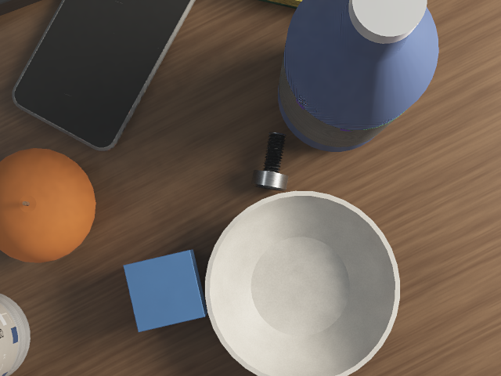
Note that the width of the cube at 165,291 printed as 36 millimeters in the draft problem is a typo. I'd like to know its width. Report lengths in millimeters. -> 43 millimeters
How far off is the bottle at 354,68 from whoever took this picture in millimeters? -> 537 millimeters
